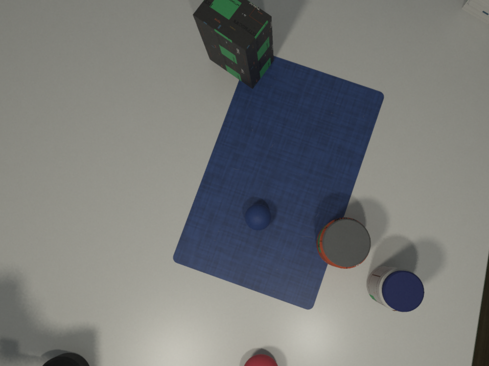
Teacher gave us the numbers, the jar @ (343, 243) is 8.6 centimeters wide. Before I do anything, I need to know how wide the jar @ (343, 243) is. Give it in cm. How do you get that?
Physical size = 8.6 cm (given)
No estimate is needed, so the answer is 8.6 cm.
